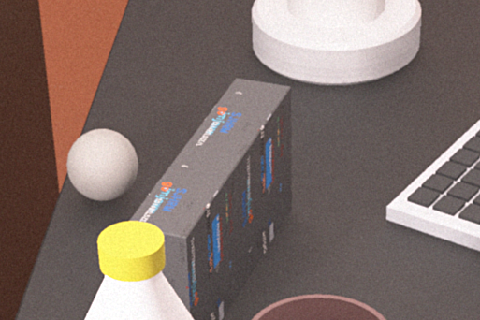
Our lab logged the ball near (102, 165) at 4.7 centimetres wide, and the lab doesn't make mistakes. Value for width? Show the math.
Real size = 4.7 cm (your figure)
There's nothing to calculate: the width is 4.7 cm.
